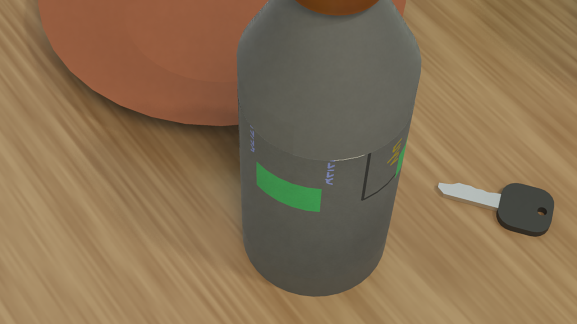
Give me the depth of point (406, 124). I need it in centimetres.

31 cm

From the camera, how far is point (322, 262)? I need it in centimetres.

35.5 cm

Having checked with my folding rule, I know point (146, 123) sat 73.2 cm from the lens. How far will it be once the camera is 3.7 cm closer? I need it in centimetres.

69.5 cm

